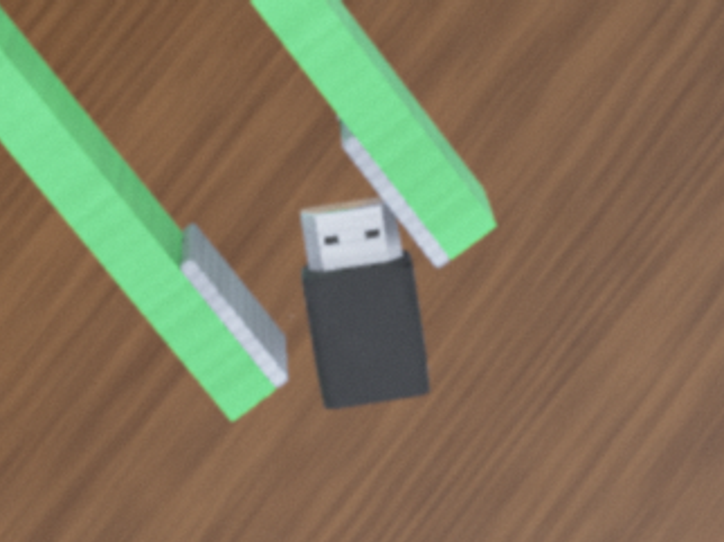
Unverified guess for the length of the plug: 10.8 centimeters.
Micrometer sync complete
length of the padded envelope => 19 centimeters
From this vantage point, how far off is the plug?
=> 42.9 centimeters
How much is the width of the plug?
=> 1.7 centimeters
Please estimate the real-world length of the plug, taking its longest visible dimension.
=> 3.1 centimeters
